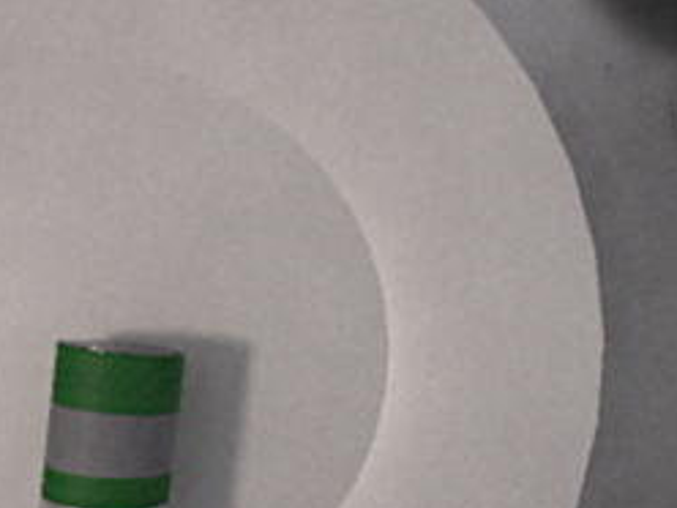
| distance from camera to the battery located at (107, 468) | 17.3cm. |
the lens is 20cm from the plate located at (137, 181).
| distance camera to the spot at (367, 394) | 19.9cm. |
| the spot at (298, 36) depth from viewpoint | 19.6cm. |
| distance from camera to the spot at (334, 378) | 19.9cm. |
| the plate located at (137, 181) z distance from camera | 20cm. |
